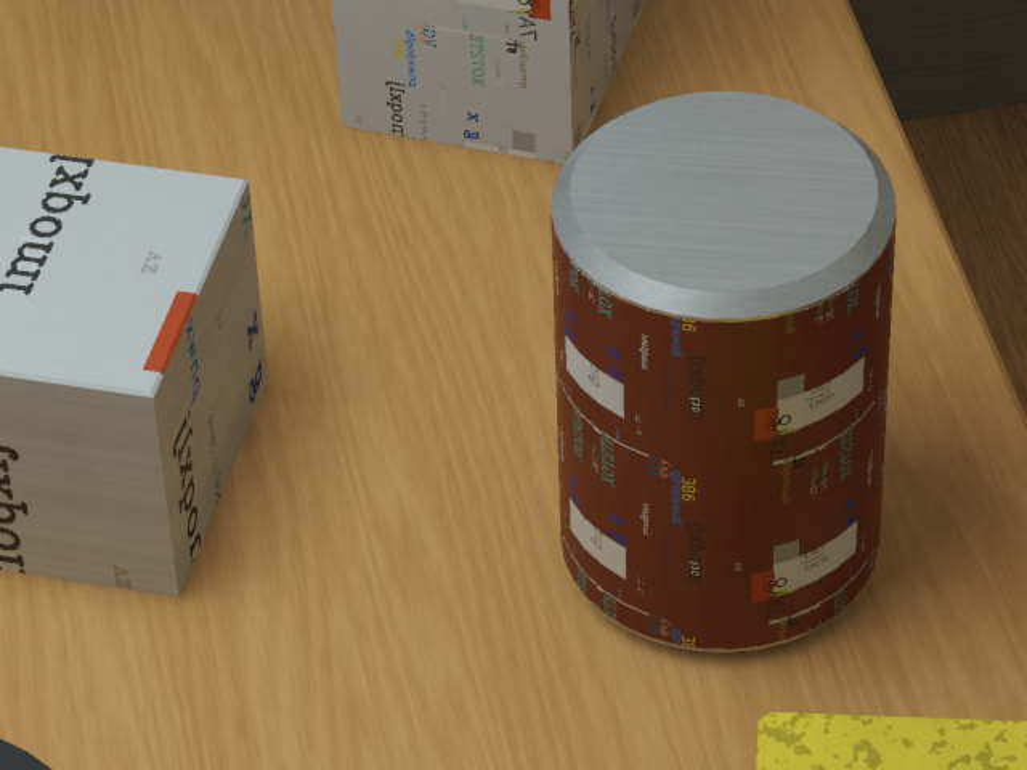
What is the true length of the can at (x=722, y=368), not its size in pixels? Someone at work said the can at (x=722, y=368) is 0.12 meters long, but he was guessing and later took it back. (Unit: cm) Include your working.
Distance ≈ 87.6 cm
Endpoints: (723, 92), (723, 650)
Size in the image = 650 − 92 = 558 px
Focal length ≈ 3940 px
Real size = distance × size in the image / focal length = 87.6 × 558 / 3940 = 12.4 cm
